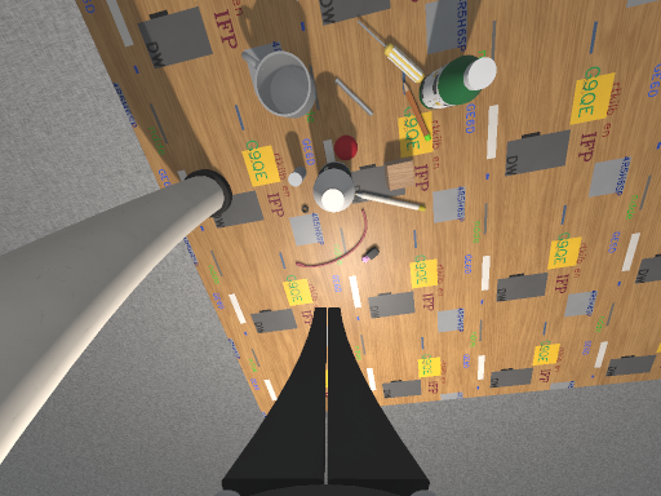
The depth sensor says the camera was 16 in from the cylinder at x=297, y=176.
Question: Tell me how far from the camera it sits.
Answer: 16 in

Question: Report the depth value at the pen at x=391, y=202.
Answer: 18.7 in

